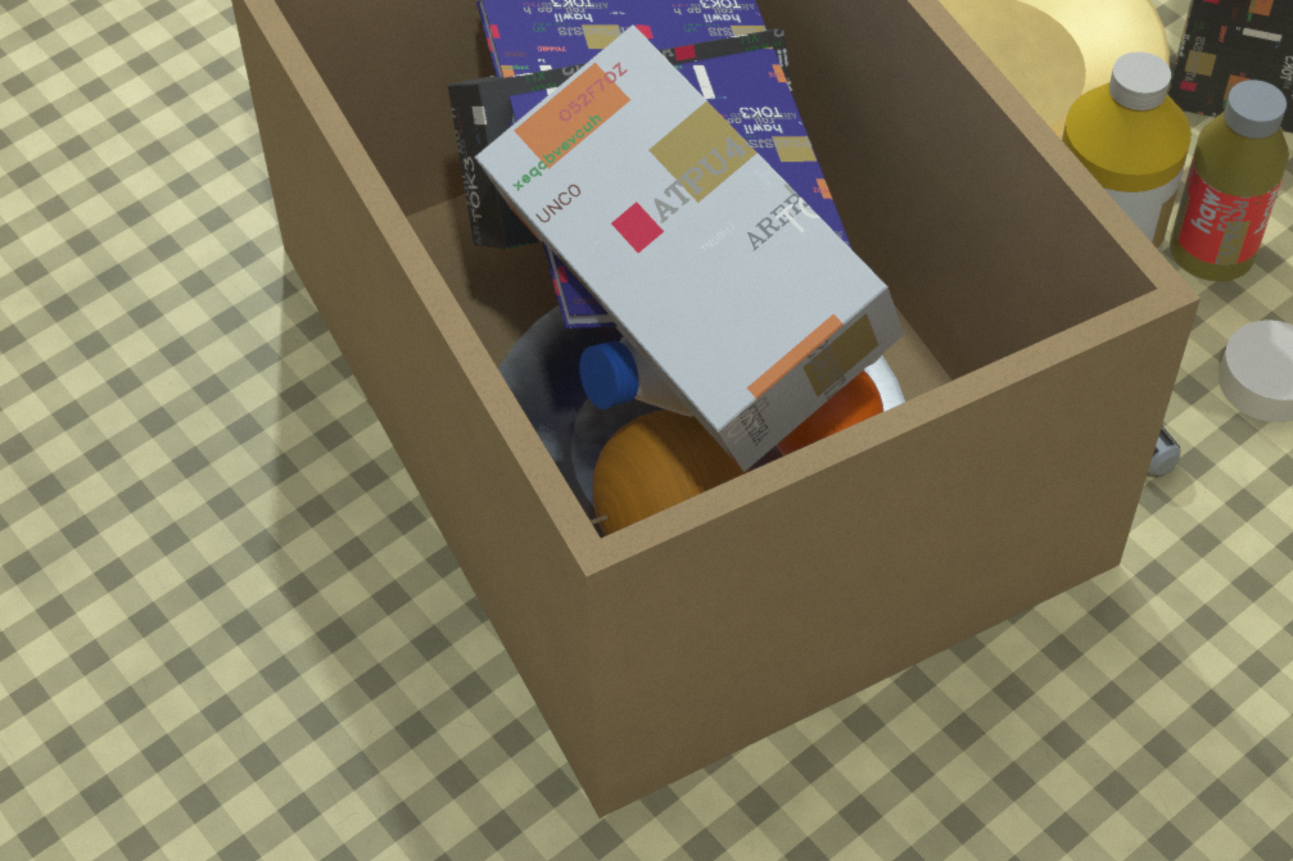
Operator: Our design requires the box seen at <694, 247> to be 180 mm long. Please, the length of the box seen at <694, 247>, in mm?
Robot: 191 mm
